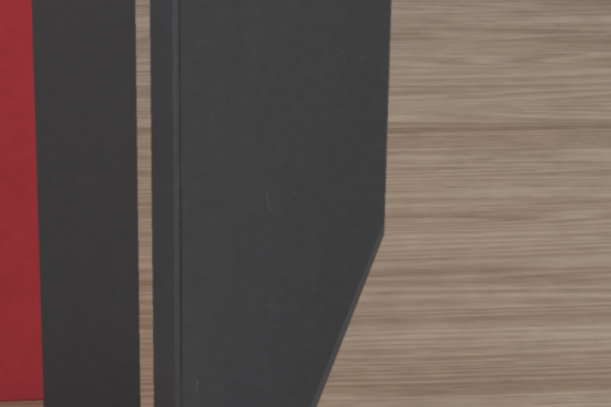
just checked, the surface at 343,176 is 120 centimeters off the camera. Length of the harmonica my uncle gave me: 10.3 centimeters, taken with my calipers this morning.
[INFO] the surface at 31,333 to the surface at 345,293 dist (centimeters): 155.5
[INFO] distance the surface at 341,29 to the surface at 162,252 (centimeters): 35.8
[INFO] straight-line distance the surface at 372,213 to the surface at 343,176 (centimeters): 12.5
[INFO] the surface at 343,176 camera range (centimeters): 120
